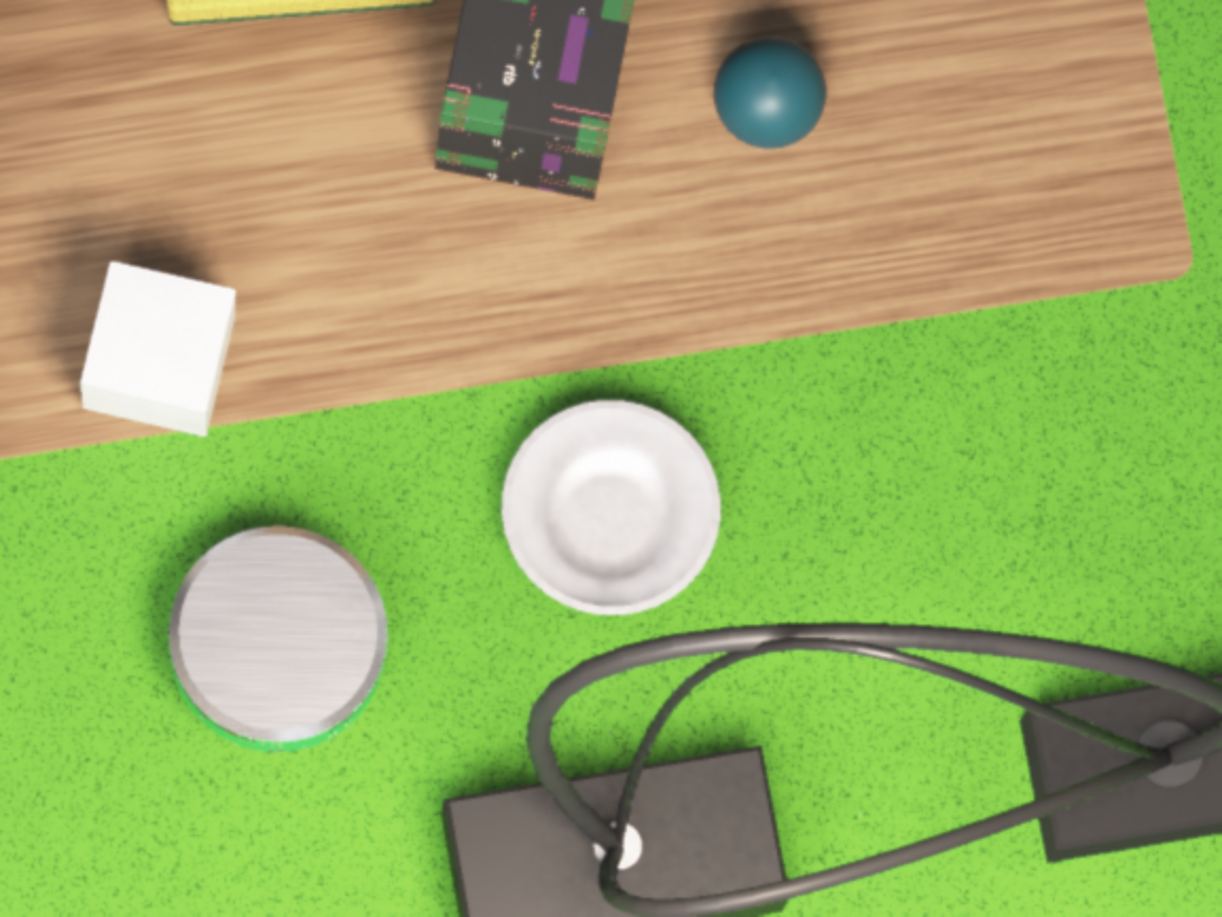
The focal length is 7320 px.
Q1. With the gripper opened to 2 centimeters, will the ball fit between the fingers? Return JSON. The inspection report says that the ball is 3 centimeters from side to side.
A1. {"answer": false}

